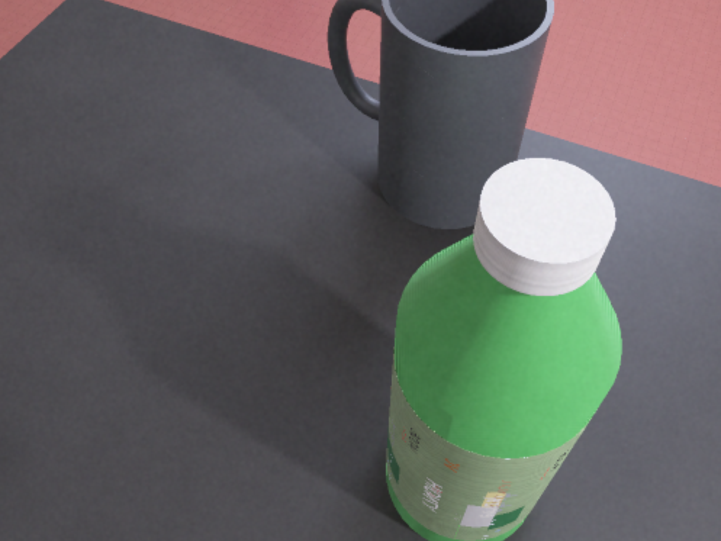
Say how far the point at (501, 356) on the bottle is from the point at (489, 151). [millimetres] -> Approximately 176 mm.
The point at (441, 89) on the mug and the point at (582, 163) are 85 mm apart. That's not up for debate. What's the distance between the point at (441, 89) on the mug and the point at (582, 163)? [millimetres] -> 85 mm.
